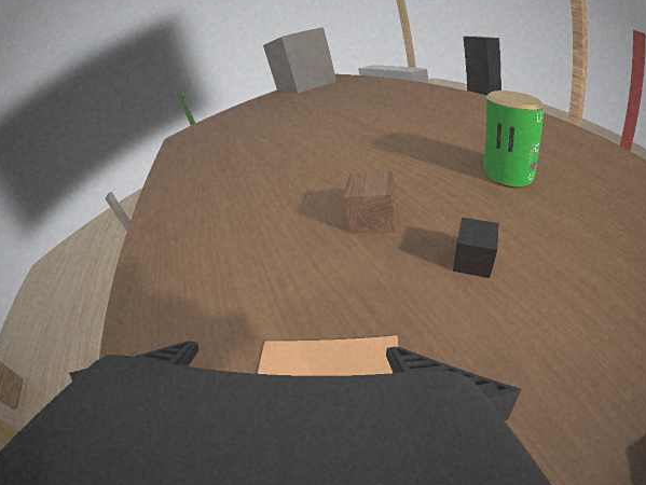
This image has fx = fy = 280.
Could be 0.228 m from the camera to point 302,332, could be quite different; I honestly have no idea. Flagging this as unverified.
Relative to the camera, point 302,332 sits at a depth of 0.223 m.
